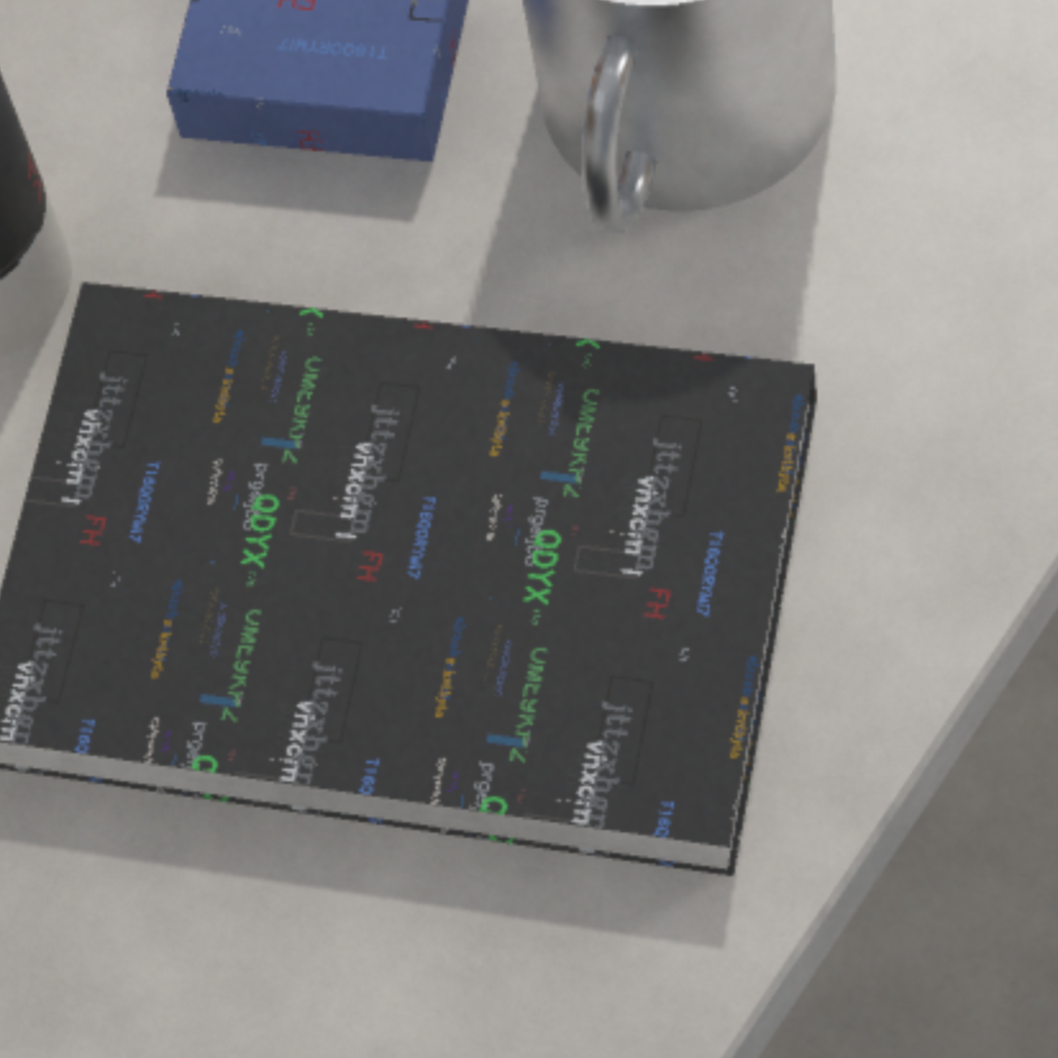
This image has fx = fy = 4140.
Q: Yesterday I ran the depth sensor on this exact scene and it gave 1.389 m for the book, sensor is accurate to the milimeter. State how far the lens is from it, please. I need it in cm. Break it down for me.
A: Depth = 138.9 cm, as given
Answer: 138.9 cm
